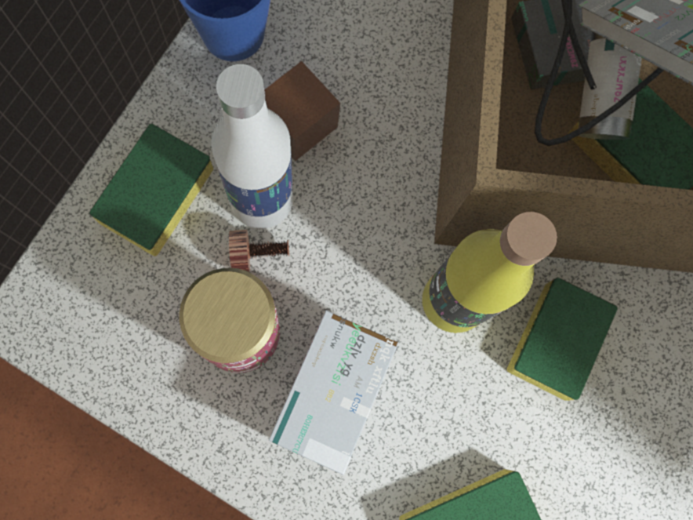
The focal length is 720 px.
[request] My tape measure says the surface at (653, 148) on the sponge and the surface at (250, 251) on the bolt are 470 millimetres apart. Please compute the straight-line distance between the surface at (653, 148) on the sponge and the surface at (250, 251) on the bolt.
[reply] 470 millimetres
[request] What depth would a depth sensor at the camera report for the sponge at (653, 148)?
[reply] about 842 millimetres
